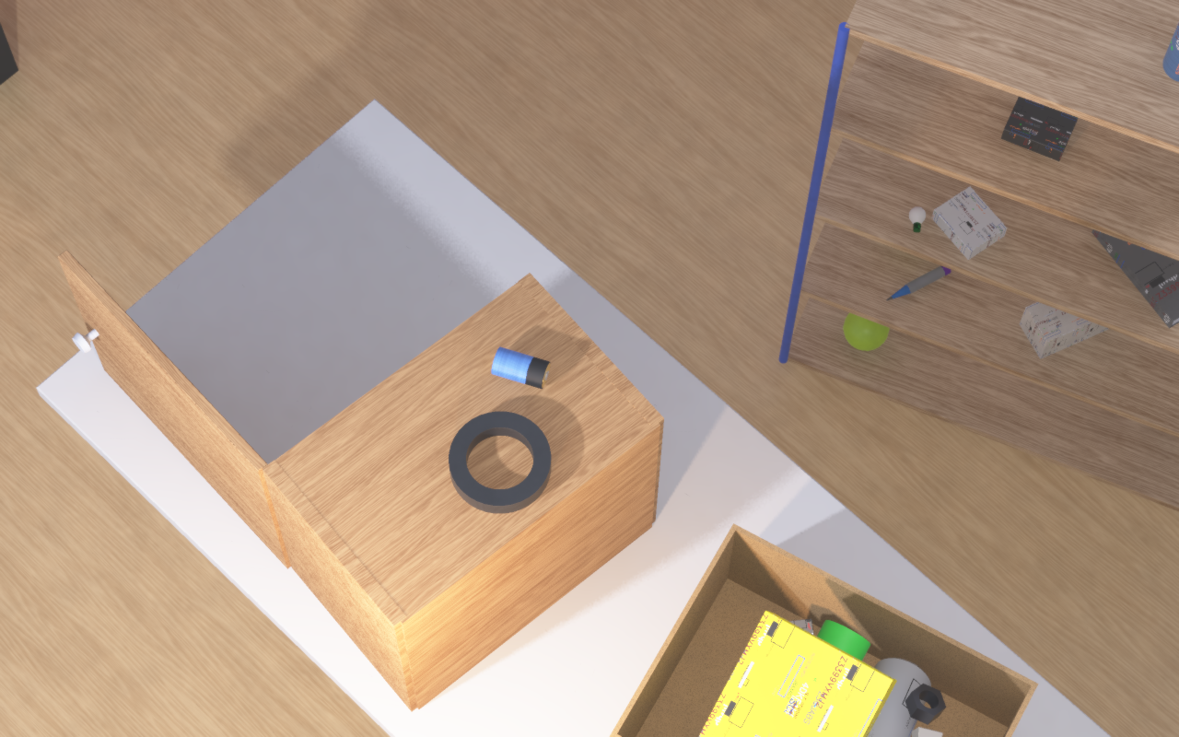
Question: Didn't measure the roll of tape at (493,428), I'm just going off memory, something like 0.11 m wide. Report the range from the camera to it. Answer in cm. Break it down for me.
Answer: Physical size ≈ 11.5 cm
Edges: (449, 462), (551, 462)
Apparent size = 551 − 449 = 102 px
Focal length ≈ 2450 px
Distance = focal length × physical size ÷ apparent size = 2450 × 11.5 ÷ 102 = 276.2 cm
